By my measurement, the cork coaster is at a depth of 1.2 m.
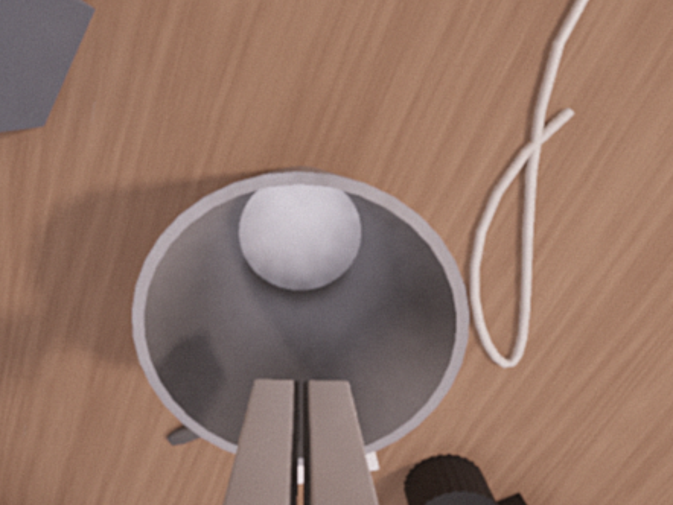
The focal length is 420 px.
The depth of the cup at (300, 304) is 0.19 m.
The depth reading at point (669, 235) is 0.21 m.
